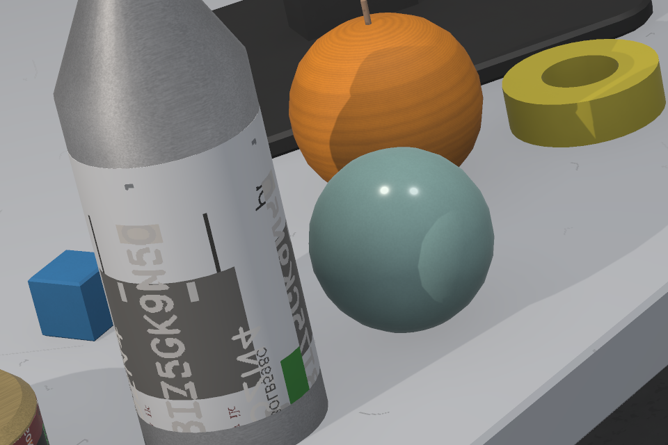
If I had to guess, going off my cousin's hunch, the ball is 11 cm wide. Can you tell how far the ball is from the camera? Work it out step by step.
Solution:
True size ≈ 6.6 cm
Edge pixels: (310, 258), (491, 222)
Size in pixels = √((491 - 310)² + (258 - 222)²) = 185 px
Focal length ≈ 2920 px
Depth = focal length × true size / size in pixels = 2920 × 6.6 / 185 = 104.2 cm
